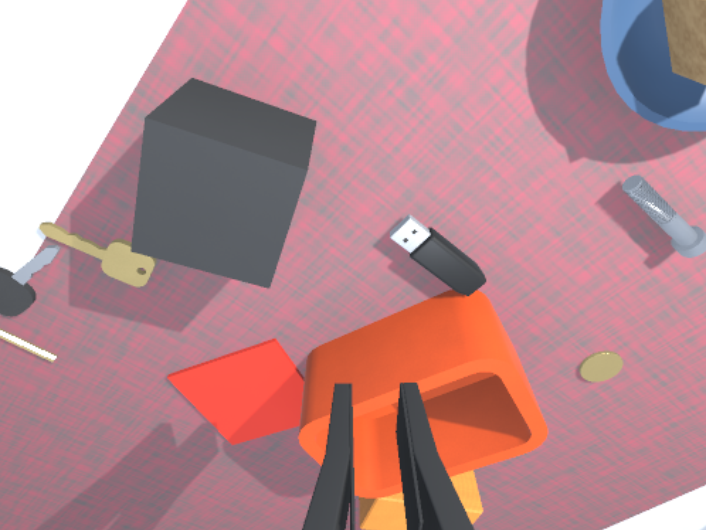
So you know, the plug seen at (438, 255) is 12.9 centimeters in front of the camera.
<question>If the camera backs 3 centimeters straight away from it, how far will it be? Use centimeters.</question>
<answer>15.9</answer>
